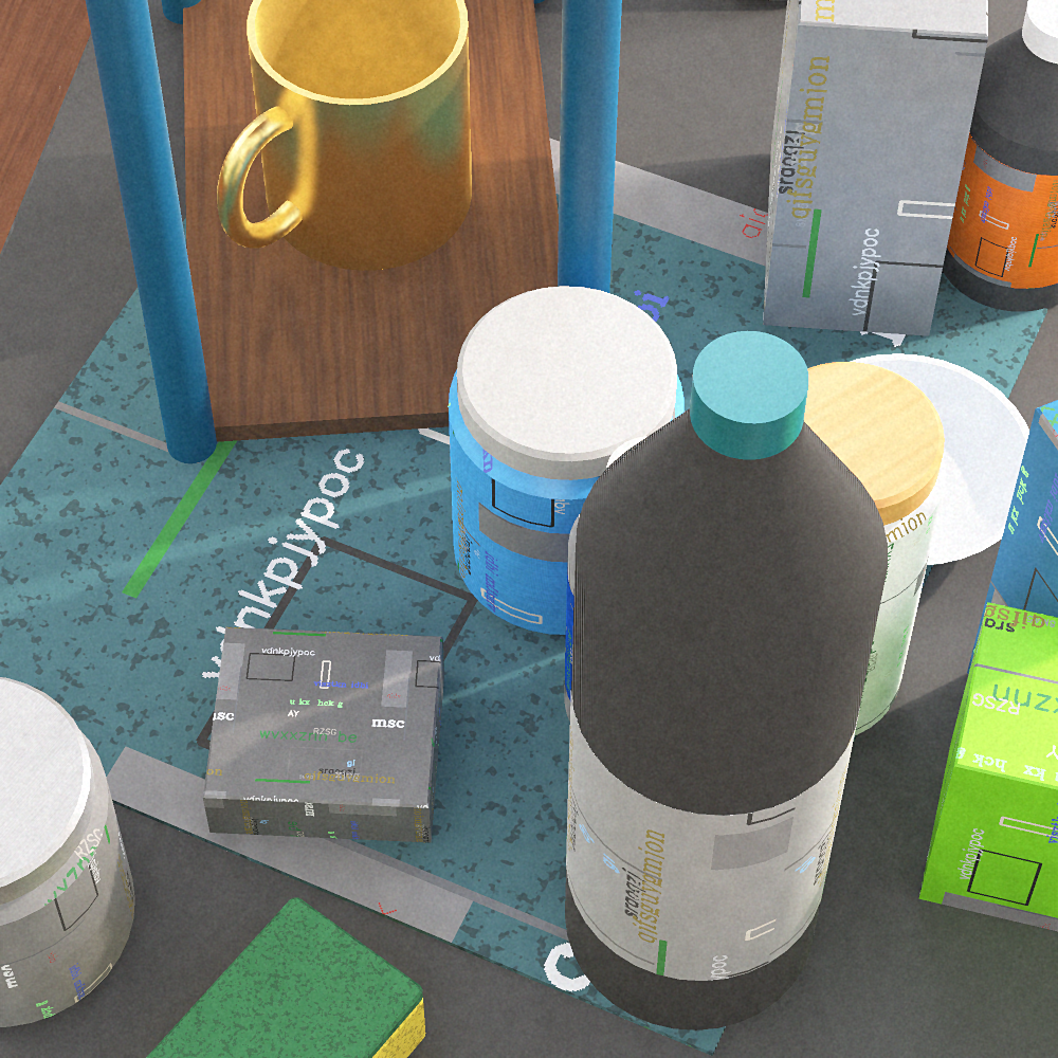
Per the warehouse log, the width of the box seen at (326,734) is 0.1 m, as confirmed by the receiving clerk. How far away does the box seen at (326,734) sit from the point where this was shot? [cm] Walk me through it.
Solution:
Actual span = 10.0 cm (given)
Edge pixels: (211, 729), (438, 739)
Span in the image = √((438 − 211)² + (739 − 729)²) = 227 px
Focal length ≈ 2740 px
Depth = focal length × actual span ÷ span in the image = 2740 × 10.0 ÷ 227 = 120.7 cm
